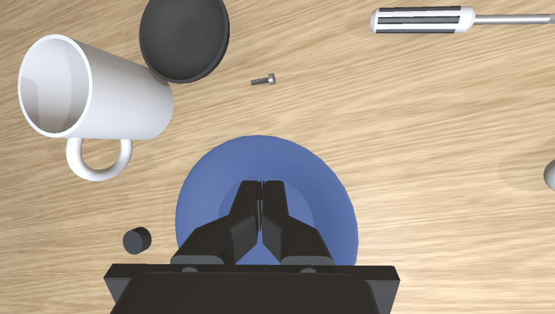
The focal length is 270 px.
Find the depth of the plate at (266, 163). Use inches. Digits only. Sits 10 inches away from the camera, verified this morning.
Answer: 10
